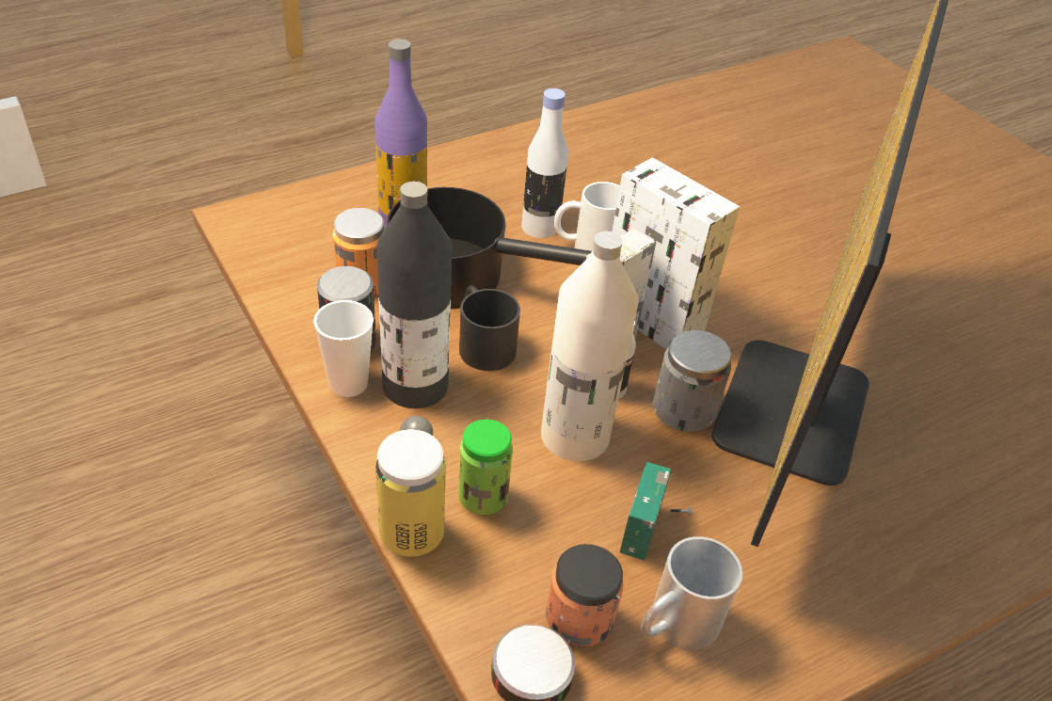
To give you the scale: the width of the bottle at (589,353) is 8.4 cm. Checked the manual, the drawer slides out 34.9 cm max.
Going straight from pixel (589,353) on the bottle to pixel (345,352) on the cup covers 31.3 cm.
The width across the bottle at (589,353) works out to 8.4 cm.
